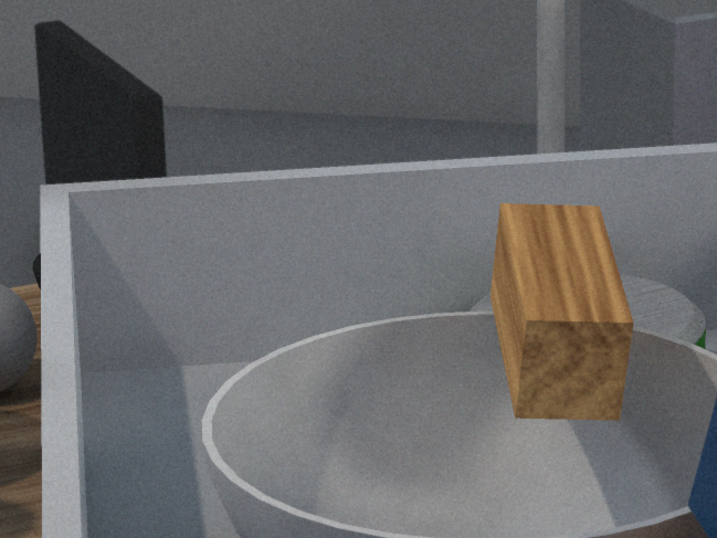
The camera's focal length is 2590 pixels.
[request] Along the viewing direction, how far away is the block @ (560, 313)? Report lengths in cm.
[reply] 79 cm
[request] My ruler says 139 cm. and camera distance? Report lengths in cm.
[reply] 139 cm
